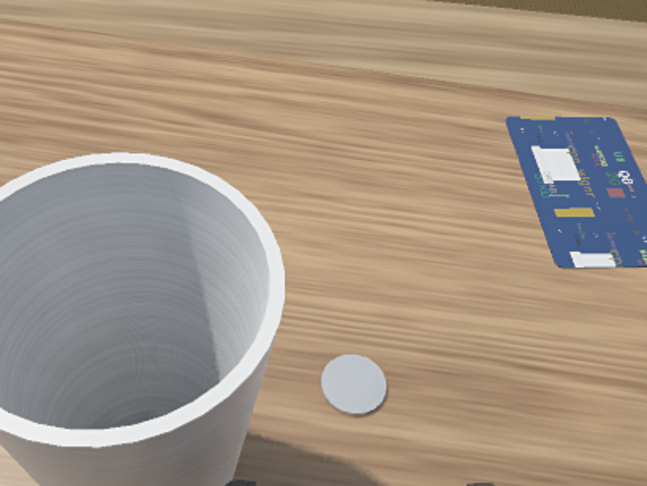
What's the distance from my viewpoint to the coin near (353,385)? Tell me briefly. The distance between the lens and the coin near (353,385) is 0.253 metres.
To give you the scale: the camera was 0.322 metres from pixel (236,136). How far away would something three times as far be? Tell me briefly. Going by the figure you gave, it's 0.966 metres.
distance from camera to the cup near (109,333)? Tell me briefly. Along the camera's viewing axis, the cup near (109,333) is 0.204 metres out.
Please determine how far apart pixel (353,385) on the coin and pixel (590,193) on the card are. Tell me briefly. Straight-line distance, pixel (353,385) on the coin to pixel (590,193) on the card: 0.142 metres.
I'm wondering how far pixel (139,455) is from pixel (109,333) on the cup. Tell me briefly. Straight-line distance, pixel (109,333) on the cup to pixel (139,455): 0.078 metres.
